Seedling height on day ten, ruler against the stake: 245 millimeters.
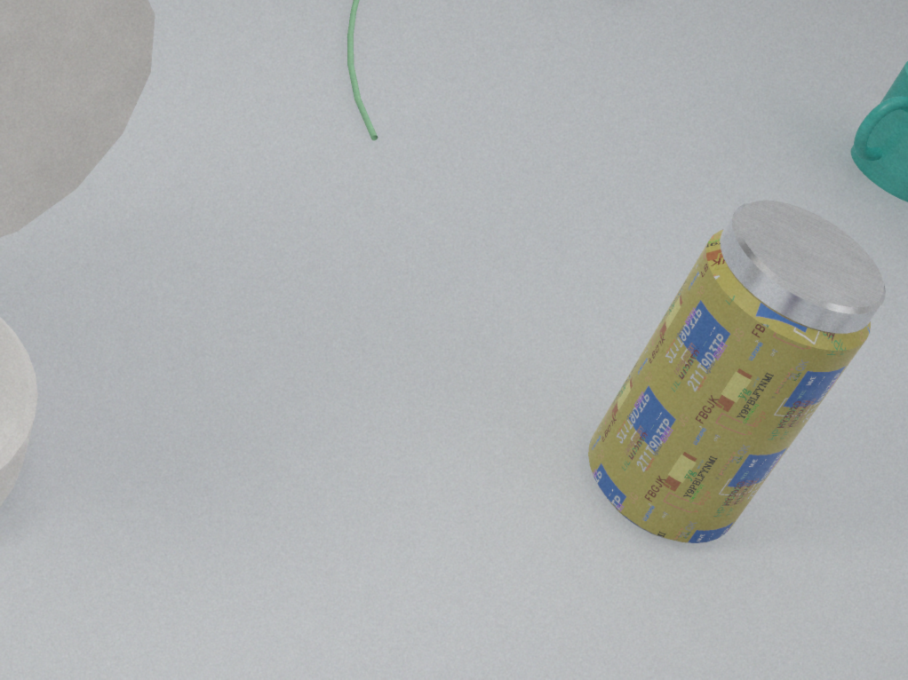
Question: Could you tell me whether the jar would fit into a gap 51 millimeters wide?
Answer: No

